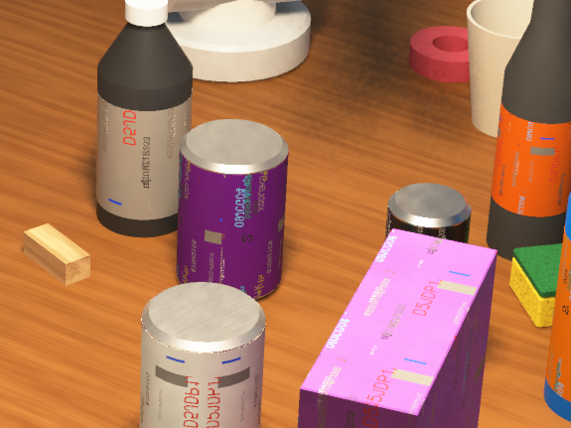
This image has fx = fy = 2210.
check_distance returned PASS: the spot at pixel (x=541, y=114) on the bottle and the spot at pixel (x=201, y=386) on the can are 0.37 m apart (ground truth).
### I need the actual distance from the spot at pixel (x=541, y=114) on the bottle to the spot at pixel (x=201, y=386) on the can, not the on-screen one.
0.37 m.

